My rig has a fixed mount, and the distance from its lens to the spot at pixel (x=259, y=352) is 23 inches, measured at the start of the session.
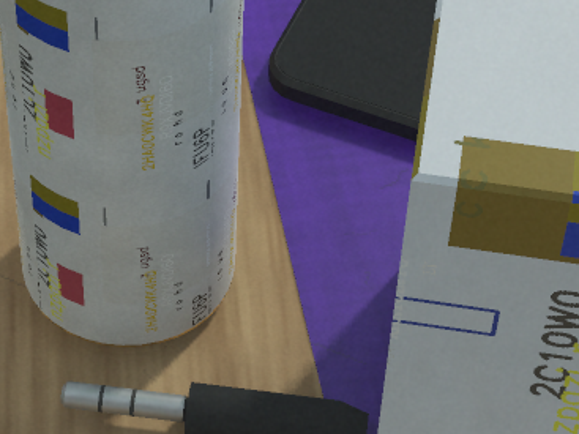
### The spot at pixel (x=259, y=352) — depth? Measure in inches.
23

